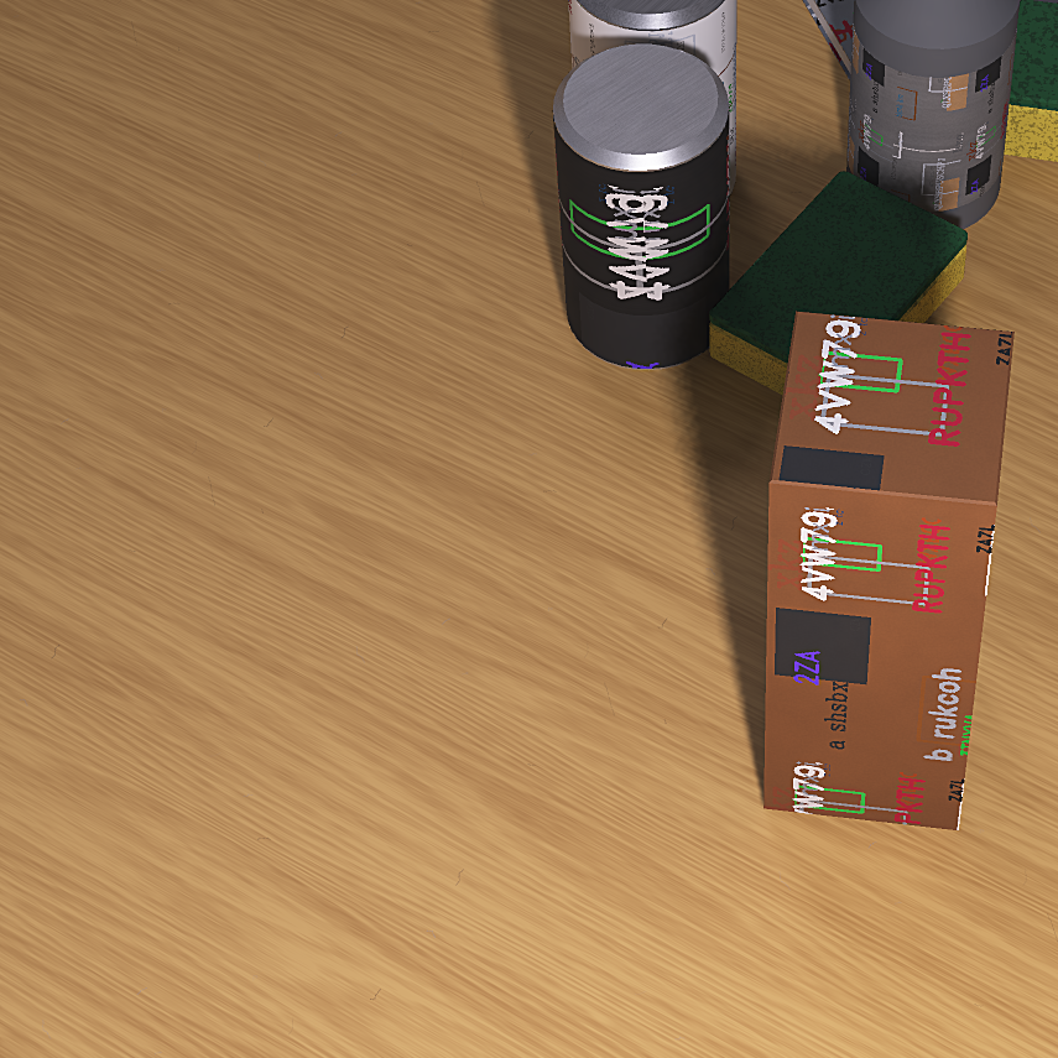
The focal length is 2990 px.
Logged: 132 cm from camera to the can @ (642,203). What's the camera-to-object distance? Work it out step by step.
Depth ≈ 132.0 cm (given)
Answer: 132.0 cm
